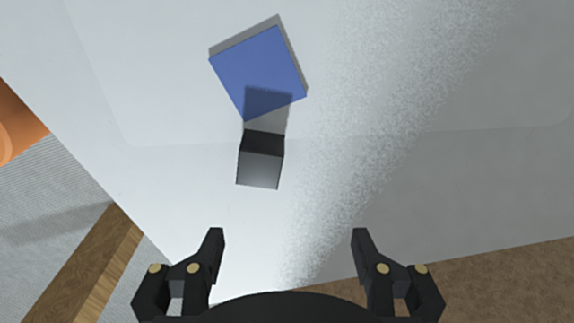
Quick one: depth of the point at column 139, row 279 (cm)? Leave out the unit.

201

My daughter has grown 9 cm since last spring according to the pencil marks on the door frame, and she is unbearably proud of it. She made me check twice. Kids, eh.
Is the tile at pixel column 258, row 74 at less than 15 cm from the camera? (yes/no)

no

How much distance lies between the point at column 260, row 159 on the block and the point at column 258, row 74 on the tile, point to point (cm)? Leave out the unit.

7

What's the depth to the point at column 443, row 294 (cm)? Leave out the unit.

53

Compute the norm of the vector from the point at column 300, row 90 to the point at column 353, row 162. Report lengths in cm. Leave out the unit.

10

